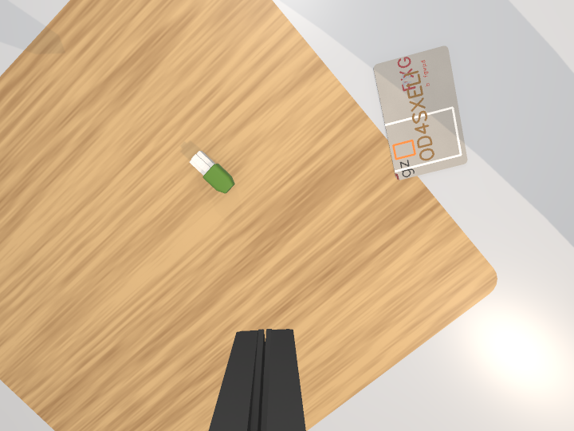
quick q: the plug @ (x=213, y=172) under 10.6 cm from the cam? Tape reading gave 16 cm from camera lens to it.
no
